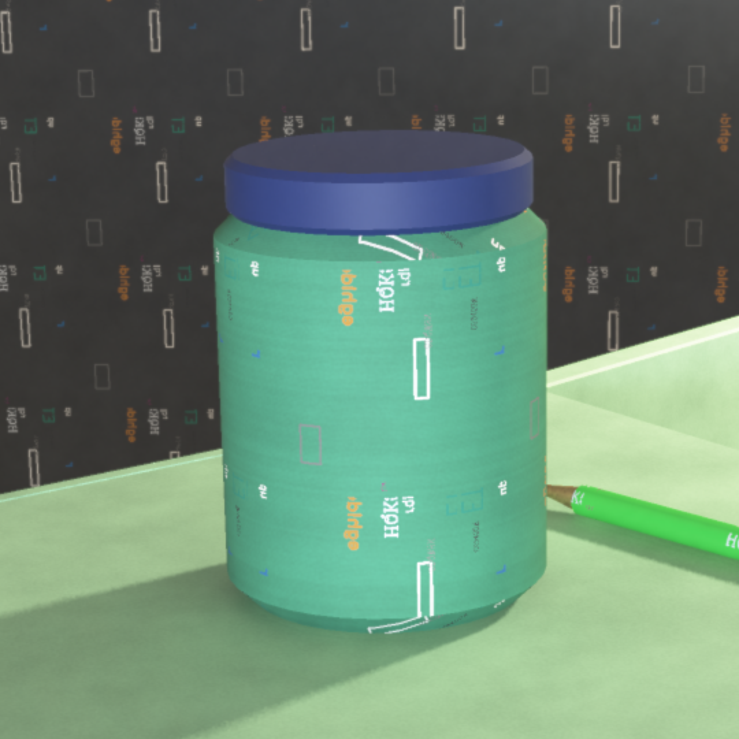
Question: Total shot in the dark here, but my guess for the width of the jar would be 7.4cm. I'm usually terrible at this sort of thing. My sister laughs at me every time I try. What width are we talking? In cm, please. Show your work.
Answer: Distance ≈ 55.7 cm
Edge pixels: (219, 383), (544, 380)
Apparent size = √((544 − 219)² + (383 − 380)²) = 325 px
Focal length ≈ 2220 px
True size = distance × apparent size ÷ focal length = 55.7 × 325 ÷ 2220 = 8.2 cm
